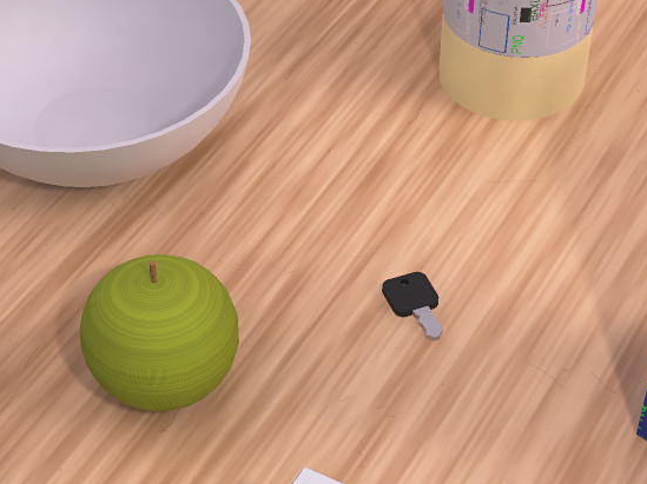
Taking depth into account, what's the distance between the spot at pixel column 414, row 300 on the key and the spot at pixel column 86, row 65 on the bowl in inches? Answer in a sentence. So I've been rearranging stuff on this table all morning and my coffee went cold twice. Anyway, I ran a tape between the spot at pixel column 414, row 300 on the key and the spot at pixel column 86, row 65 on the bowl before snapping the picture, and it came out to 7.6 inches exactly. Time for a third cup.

The stated value is 7.6 inches.

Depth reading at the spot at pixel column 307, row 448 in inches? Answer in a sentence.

It's 20.8 inches away.

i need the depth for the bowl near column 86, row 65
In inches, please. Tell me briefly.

Depth: 26.4 inches.

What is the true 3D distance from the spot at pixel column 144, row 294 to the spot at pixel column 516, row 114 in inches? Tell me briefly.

Straight line: 8.3 inches.

